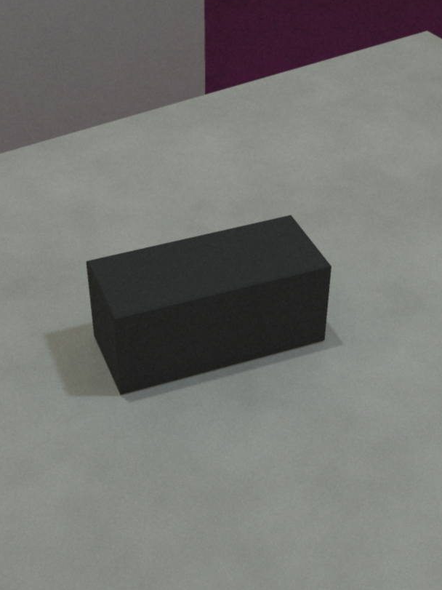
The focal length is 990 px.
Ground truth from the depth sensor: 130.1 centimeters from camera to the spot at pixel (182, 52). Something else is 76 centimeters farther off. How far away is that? 206.1 centimeters.
